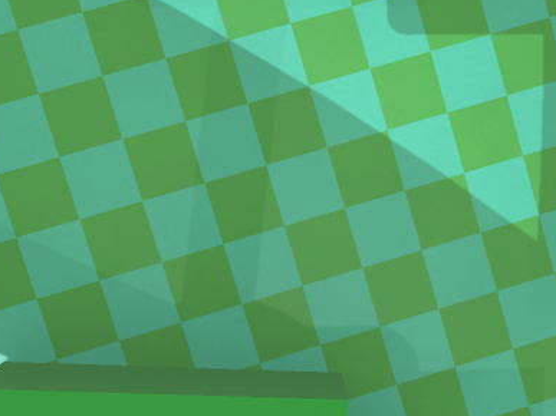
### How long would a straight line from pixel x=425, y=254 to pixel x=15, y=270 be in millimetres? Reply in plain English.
The 3D distance between pixel x=425, y=254 and pixel x=15, y=270 comes to 90 mm.

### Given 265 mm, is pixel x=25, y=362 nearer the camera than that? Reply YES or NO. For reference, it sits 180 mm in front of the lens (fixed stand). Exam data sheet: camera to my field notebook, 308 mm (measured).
YES.

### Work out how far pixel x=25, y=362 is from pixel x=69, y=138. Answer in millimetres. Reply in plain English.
From pixel x=25, y=362 to pixel x=69, y=138 it is 49 mm.

